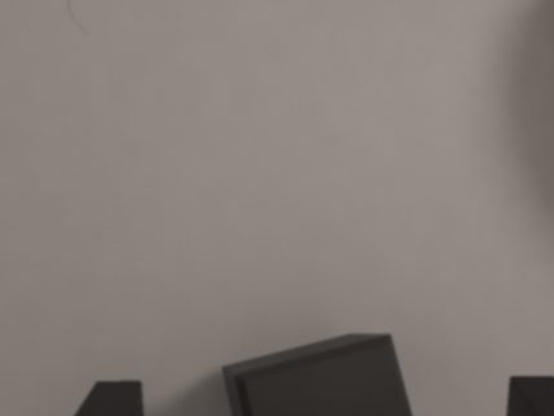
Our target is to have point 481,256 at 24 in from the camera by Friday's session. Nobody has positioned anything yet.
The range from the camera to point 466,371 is 6 in.
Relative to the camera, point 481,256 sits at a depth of 6 in.
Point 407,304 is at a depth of 6 in.
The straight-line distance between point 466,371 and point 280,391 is 2 in.
